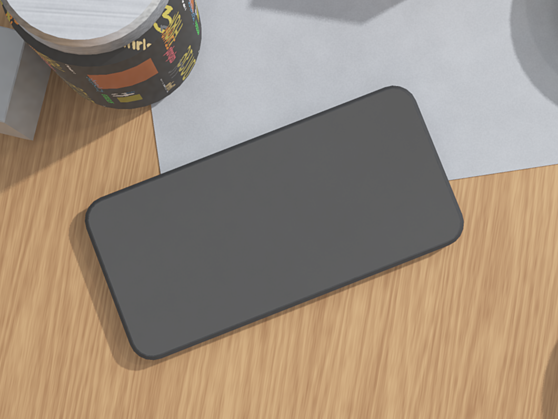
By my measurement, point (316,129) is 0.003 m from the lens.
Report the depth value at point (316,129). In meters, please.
It looks closer to 0.441 m, so I'd double-check that 0.003 m.
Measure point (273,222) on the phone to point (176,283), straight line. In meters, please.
0.049 m
